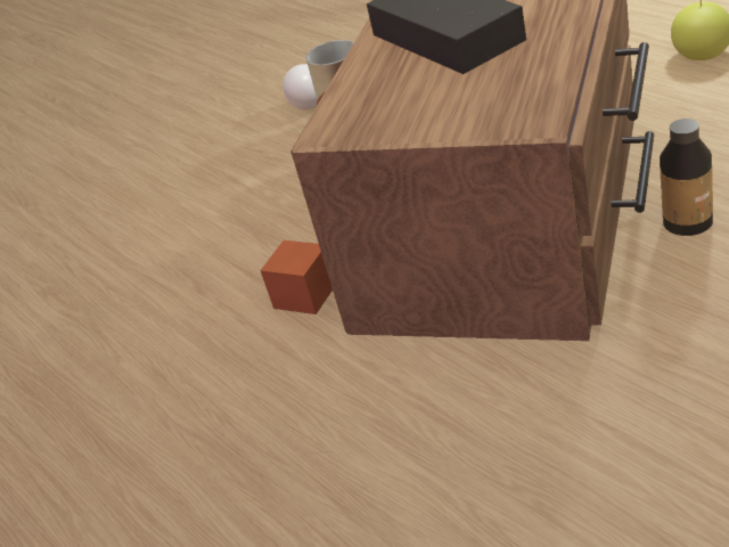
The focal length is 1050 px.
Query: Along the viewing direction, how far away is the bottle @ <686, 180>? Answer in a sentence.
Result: That's 44.1 inches.
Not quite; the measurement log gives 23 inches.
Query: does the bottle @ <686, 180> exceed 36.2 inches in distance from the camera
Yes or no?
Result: no
